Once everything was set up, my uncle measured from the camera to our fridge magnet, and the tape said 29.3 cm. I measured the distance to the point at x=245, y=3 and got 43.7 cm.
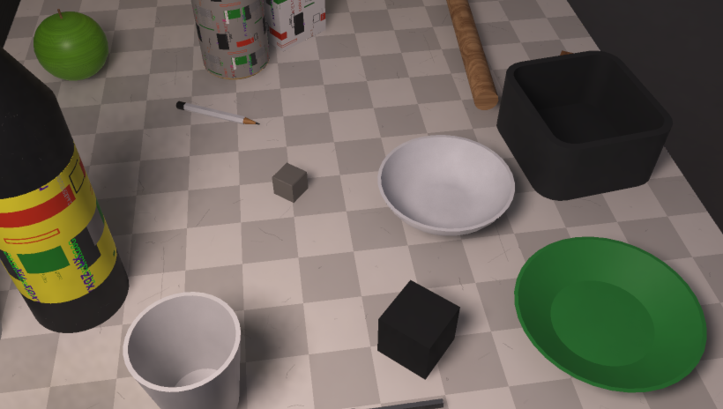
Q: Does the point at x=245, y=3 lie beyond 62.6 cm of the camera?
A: No.
